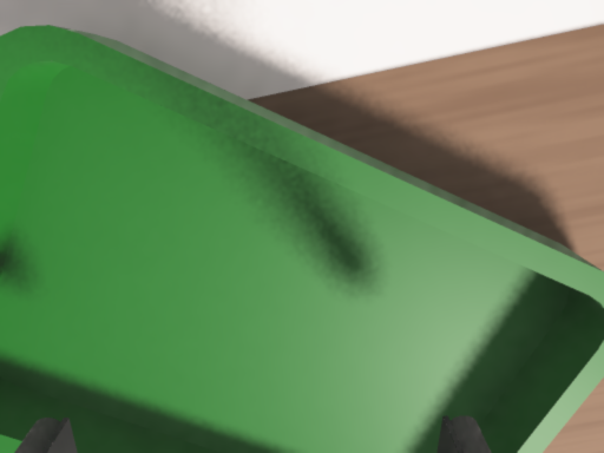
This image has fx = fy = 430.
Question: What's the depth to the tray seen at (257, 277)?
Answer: Around 14.5 cm

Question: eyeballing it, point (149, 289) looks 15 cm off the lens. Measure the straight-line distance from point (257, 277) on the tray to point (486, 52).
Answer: Around 9.8 cm

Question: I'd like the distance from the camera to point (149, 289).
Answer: Around 14.6 cm

